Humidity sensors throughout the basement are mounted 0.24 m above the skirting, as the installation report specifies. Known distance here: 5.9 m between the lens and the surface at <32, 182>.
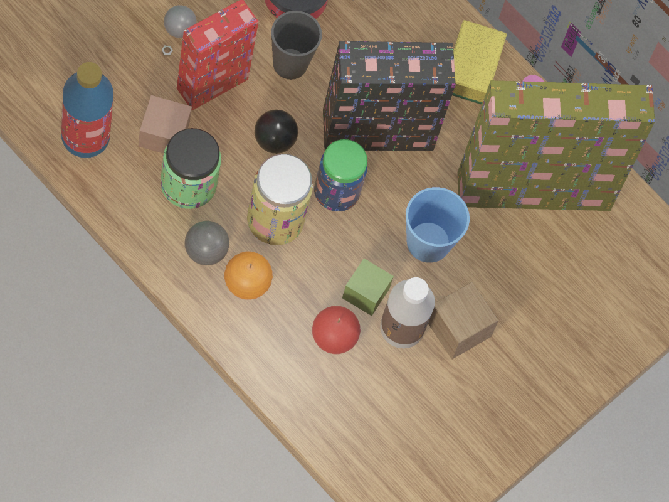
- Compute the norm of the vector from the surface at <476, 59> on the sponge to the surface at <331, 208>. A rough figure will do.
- 0.4 m
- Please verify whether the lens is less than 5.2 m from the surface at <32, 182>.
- No
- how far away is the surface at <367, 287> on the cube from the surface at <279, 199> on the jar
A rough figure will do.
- 0.2 m
